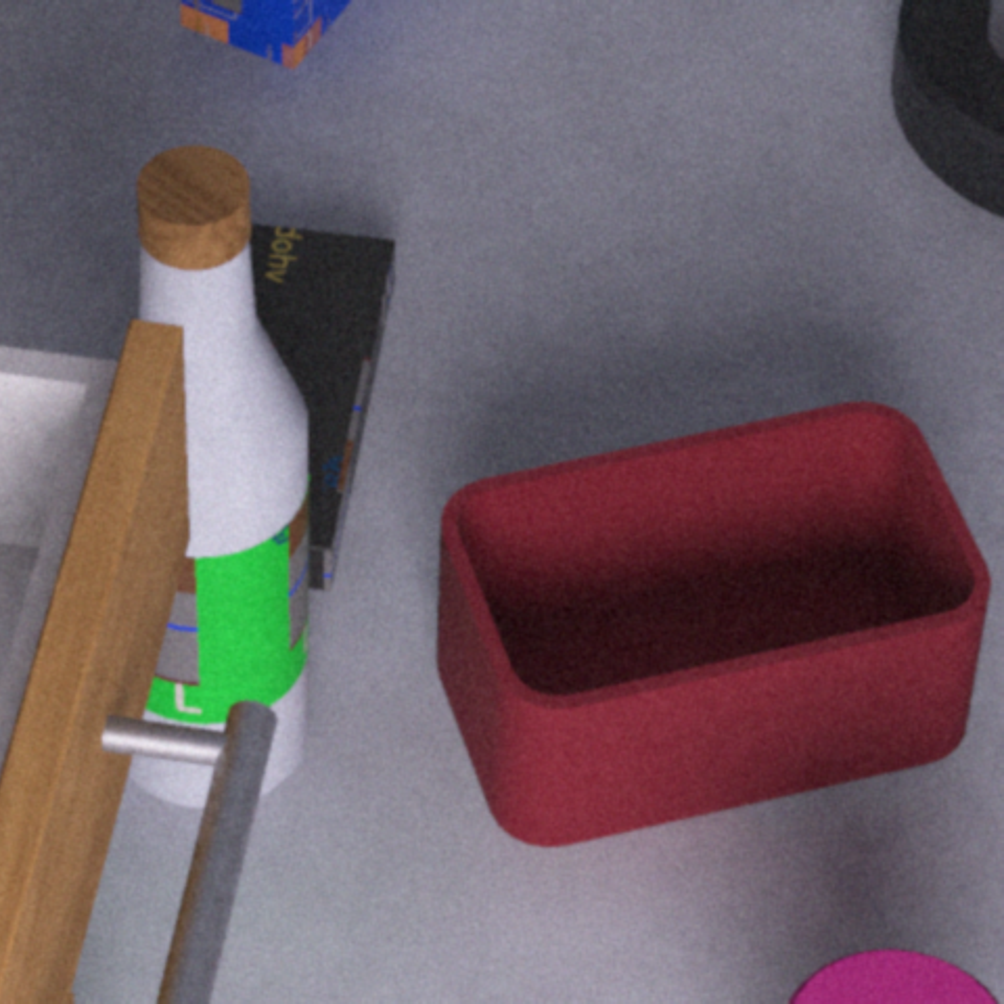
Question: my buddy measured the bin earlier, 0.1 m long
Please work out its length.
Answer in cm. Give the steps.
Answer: Actual span = 10.0 cm (your figure)
No estimate is needed, so the answer is 10.0 cm.
